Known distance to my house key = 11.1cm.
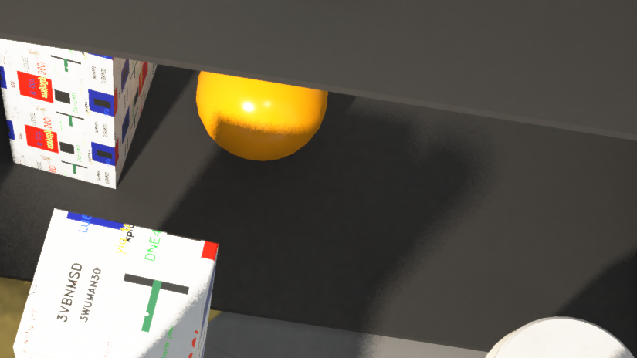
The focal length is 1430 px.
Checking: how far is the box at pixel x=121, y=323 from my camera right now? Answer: Roughly 62.5cm
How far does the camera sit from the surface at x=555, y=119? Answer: Roughly 59.8cm
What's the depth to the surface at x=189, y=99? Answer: Roughly 89.4cm
